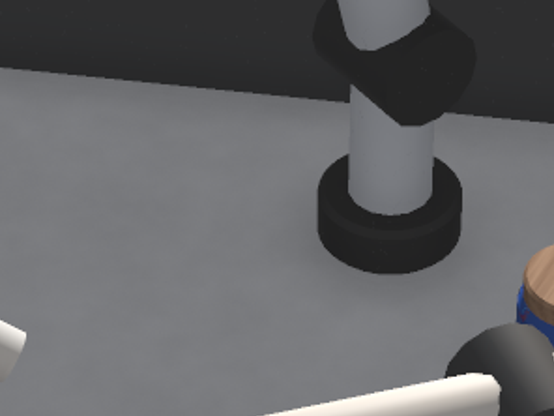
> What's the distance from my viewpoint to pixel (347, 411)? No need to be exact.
about 2.2 meters
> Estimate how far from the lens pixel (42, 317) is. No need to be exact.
about 2.7 meters
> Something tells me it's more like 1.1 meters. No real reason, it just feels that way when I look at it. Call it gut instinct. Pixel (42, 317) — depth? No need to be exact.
about 2.7 meters
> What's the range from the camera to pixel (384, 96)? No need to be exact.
about 2.7 meters
